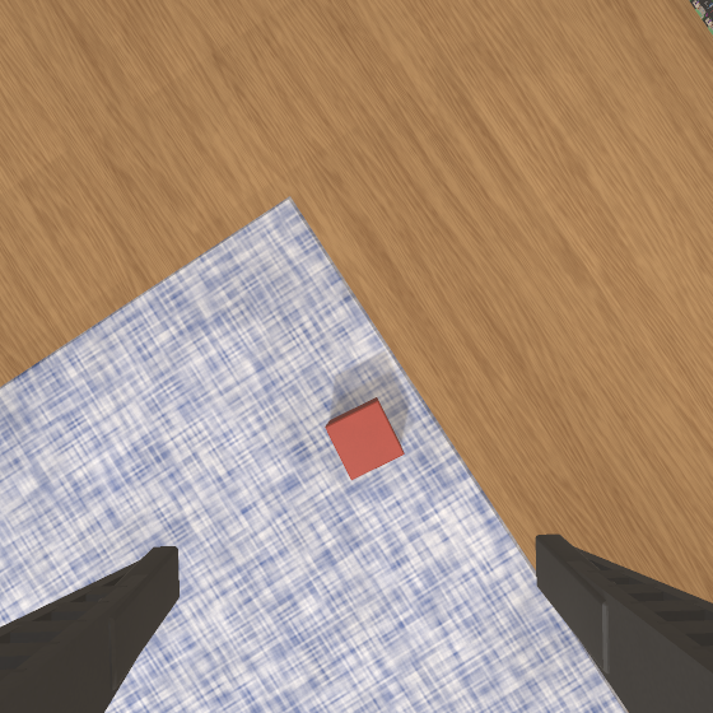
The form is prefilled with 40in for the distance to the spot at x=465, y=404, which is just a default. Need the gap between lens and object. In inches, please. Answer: 45.9in.
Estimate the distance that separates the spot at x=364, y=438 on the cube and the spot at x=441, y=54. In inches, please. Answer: Somewhere around 47.9in.
